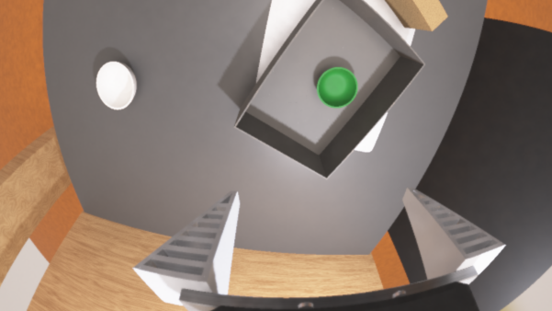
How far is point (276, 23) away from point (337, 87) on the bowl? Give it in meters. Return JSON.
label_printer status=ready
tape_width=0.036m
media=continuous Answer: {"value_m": 0.162}
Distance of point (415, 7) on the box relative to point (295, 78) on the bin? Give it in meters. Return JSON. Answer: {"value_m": 0.246}
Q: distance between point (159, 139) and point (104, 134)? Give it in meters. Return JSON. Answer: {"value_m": 0.162}
